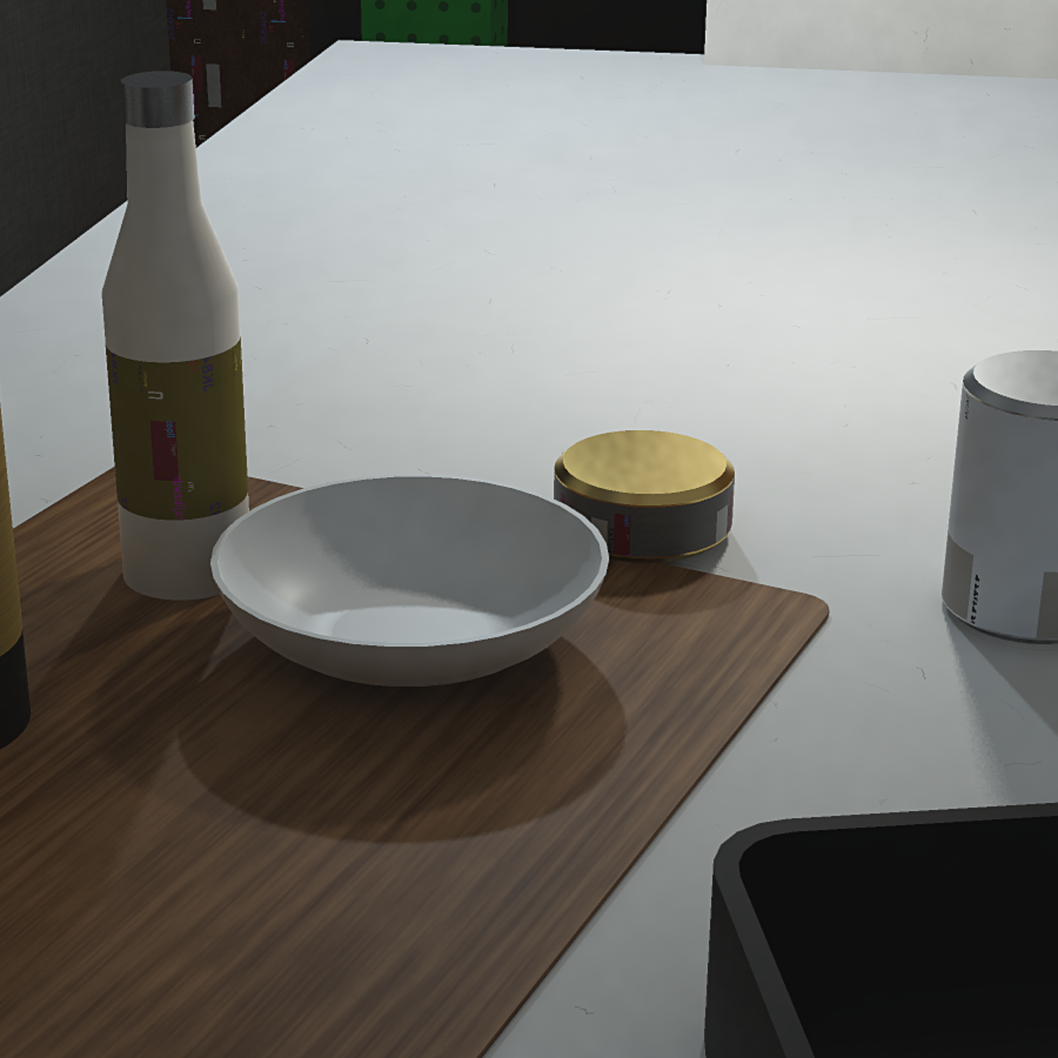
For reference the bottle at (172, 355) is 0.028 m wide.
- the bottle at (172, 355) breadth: 0.028 m
